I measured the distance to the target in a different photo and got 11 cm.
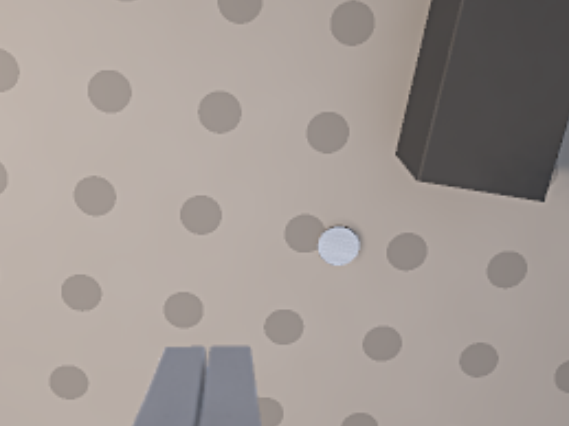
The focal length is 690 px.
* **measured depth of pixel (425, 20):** 27 cm
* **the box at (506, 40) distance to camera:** 23 cm
